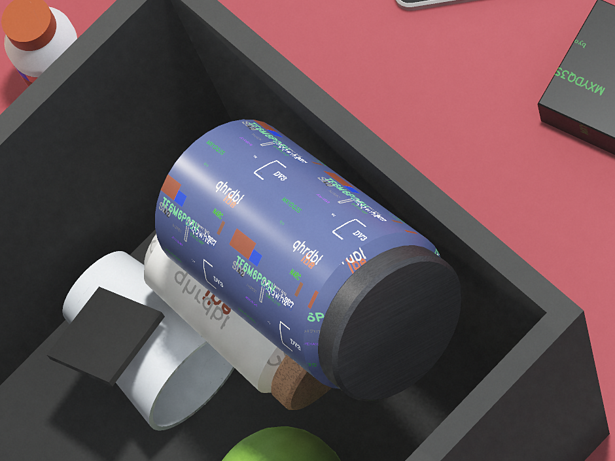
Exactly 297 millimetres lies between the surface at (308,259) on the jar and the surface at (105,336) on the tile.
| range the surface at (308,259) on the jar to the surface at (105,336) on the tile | 297 millimetres |
